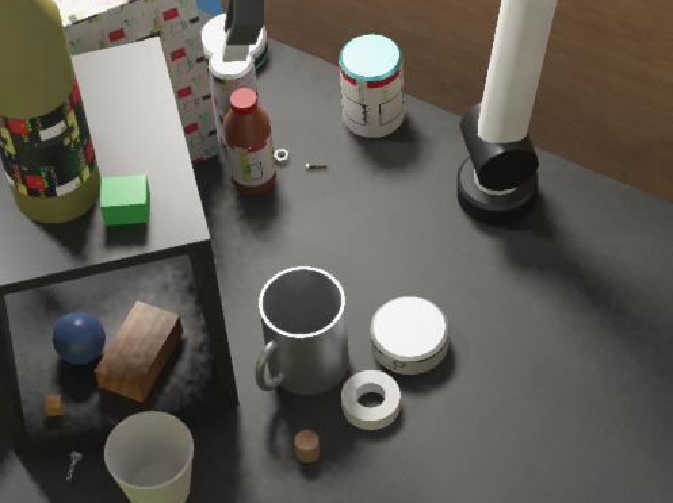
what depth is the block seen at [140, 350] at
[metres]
1.9 m
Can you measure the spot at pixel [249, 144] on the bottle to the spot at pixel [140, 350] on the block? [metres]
0.28 m
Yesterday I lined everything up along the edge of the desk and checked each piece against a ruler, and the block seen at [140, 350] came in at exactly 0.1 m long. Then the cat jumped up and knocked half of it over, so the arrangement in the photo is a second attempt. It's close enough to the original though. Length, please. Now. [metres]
0.1 m
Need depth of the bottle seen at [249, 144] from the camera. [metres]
1.92 m
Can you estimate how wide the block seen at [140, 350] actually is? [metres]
0.06 m
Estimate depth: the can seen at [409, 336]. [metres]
1.81 m
